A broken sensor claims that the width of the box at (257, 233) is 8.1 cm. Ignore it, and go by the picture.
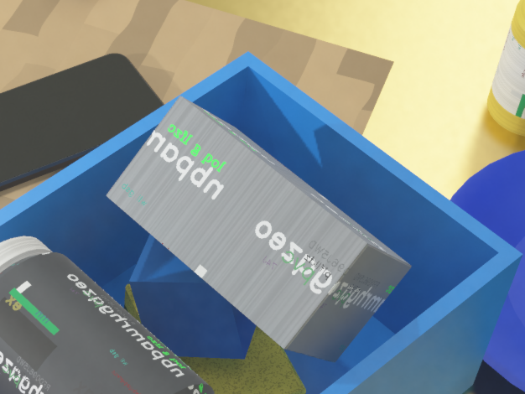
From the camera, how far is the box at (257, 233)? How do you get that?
Actual size ≈ 7.0 cm
Edge pixels: (212, 287), (298, 178)
Apparent size = √((298 - 212)² + (287 - 178)²) = 139 px
Focal length ≈ 1560 px
Distance = focal length × actual size / apparent size = 1560 × 7.0 / 139 = 78.6 cm
